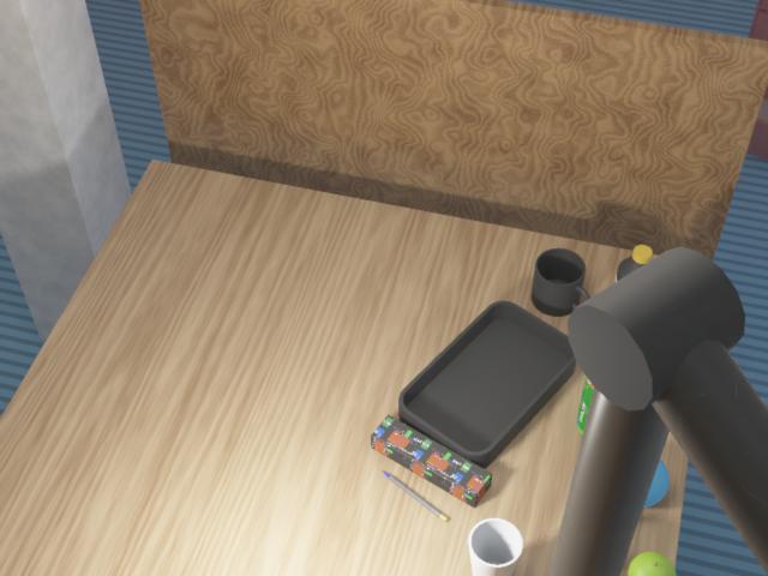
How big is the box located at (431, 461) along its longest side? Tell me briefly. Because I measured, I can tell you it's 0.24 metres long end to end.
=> It's 0.24 metres long.
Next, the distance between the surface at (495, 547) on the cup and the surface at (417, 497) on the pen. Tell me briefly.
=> It comes to 0.18 metres.
